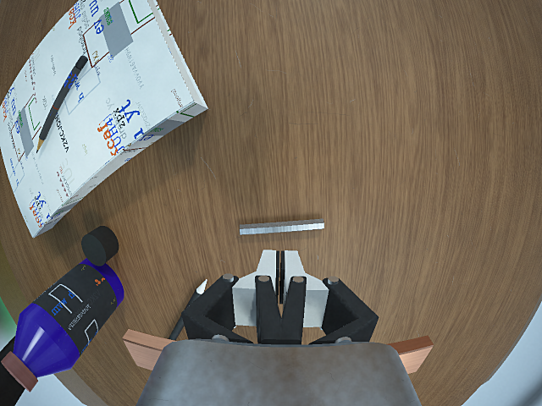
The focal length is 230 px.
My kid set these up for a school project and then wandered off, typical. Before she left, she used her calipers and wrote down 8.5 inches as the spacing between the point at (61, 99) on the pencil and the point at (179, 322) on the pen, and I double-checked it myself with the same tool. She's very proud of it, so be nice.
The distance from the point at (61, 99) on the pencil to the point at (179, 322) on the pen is 8.5 inches.
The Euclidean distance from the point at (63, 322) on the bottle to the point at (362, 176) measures 9.8 inches.
